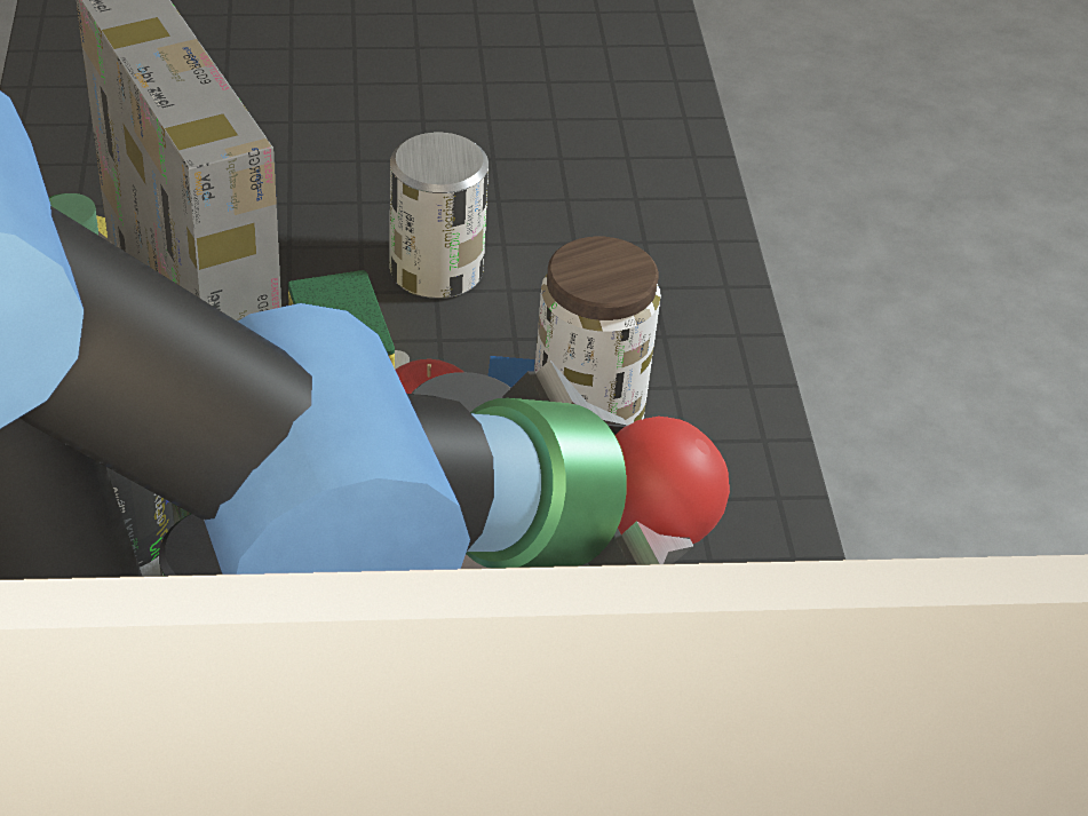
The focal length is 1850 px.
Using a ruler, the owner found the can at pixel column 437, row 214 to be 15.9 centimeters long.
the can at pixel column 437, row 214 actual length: 15.9 centimeters.
